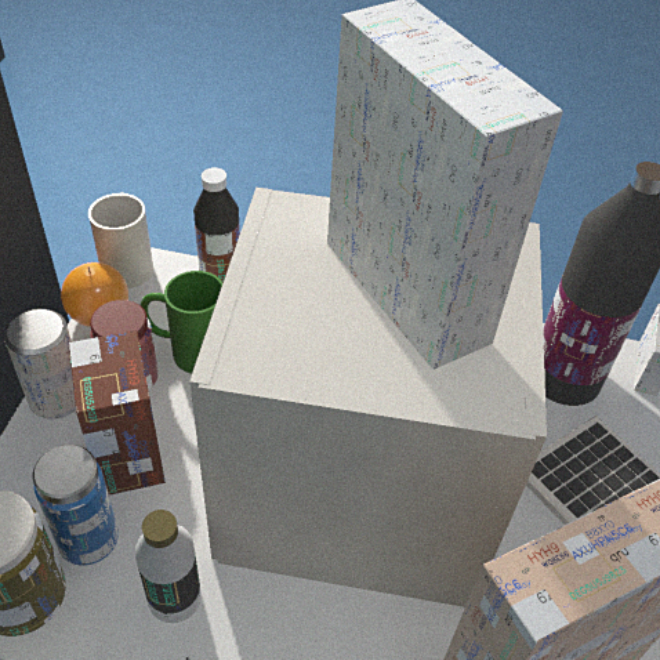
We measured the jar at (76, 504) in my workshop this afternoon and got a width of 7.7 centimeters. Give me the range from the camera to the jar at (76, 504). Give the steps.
Real size ≈ 7.7 cm (as stated)
Edge pixels: (45, 515), (106, 494)
Apparent size = sqrt((106 - 45)^2 + (515 - 494)^2) = 65 px
Focal length ≈ 810 px
Distance = focal length * real size / apparent size = 810 * 7.7 / 65 = 96.0 cm
